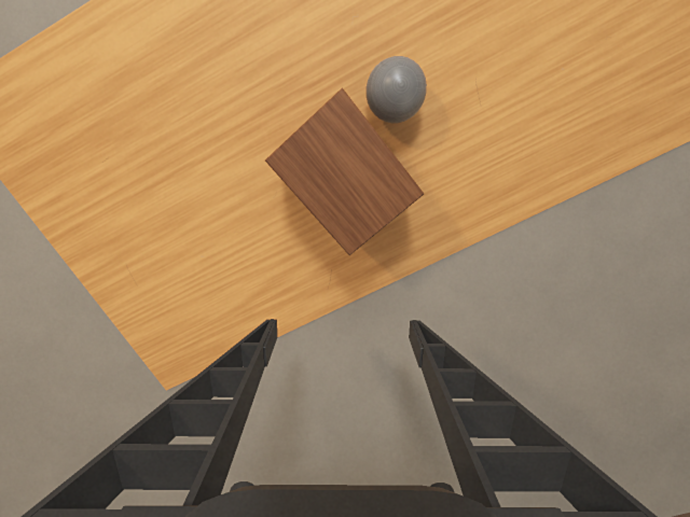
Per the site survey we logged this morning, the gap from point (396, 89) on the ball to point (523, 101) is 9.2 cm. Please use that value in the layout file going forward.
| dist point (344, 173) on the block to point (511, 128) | 12.3 cm |
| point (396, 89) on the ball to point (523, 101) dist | 9.2 cm |
